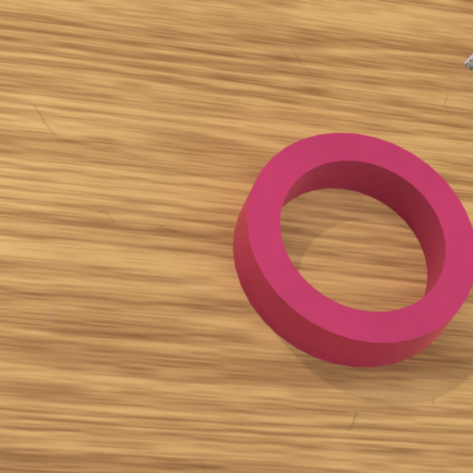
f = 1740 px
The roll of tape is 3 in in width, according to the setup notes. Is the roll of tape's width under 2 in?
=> no
